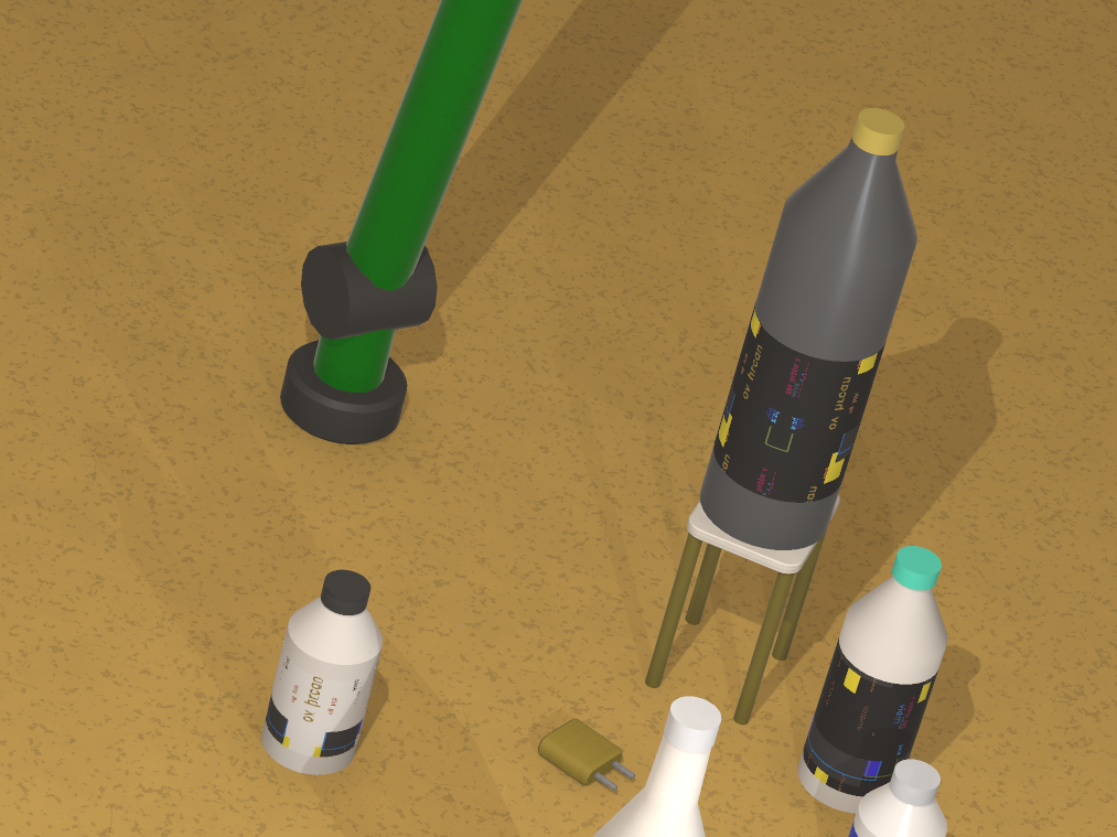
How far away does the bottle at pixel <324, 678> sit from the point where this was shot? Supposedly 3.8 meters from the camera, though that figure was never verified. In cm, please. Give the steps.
Real size ≈ 6.1 cm
Edges: (279, 660), (372, 683)
Apparent size = √((372 − 279)² + (683 − 660)²) = 96 px
Focal length ≈ 5000 px
Distance from the camera = focal length × real size ÷ apparent size = 5000 × 6.1 ÷ 96 = 317.7 cm
